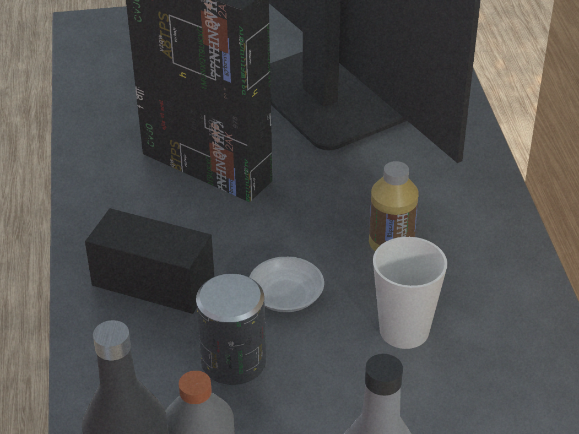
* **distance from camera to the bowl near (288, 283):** 147 centimetres
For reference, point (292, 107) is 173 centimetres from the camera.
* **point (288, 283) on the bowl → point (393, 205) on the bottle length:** 16 centimetres
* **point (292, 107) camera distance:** 173 centimetres
